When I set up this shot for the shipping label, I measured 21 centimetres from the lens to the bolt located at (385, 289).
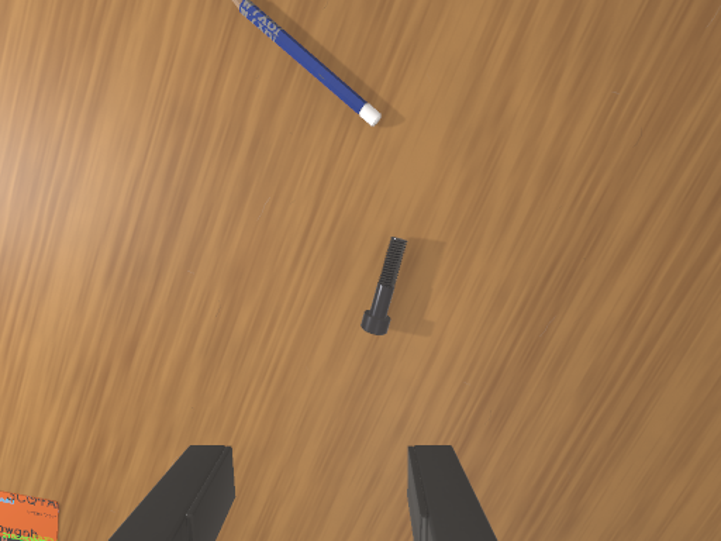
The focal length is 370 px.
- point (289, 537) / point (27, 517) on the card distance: 18.8 centimetres
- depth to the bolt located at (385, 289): 21 centimetres
